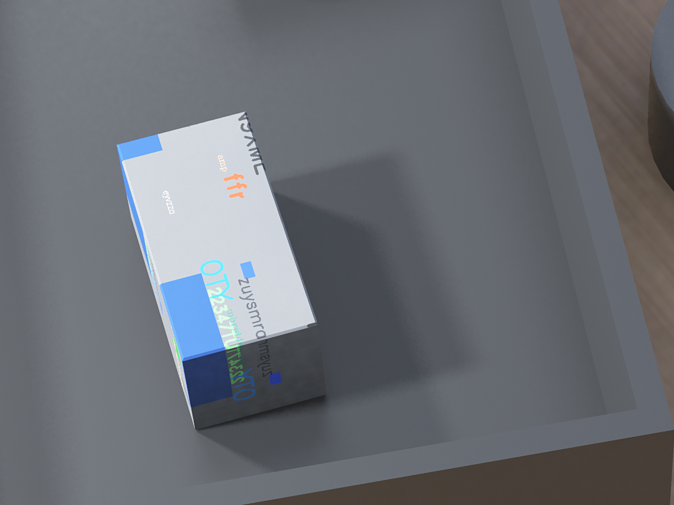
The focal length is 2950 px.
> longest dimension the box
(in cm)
11.3 centimeters
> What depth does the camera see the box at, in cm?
108.6 centimeters
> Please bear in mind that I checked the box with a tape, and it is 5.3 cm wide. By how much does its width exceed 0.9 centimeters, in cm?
4.4 centimeters
